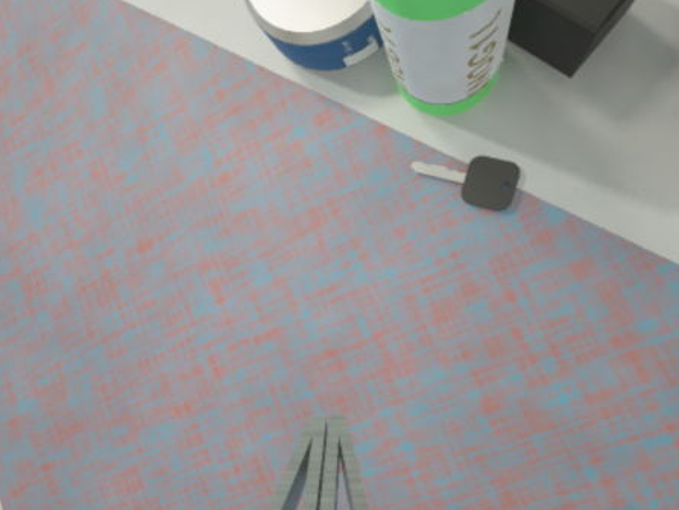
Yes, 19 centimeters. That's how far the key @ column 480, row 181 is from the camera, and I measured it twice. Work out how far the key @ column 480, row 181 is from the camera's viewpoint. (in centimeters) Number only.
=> 19
